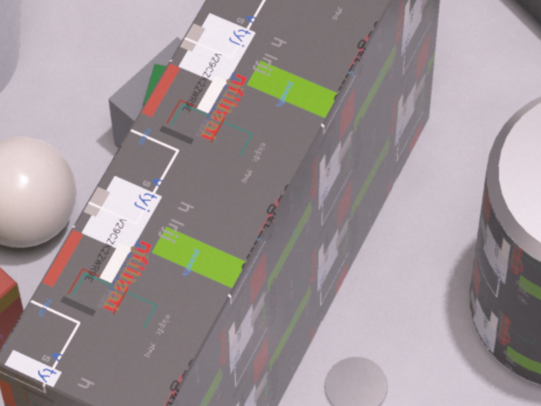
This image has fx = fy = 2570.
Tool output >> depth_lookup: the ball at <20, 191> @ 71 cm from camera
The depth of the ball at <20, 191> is 71 cm.
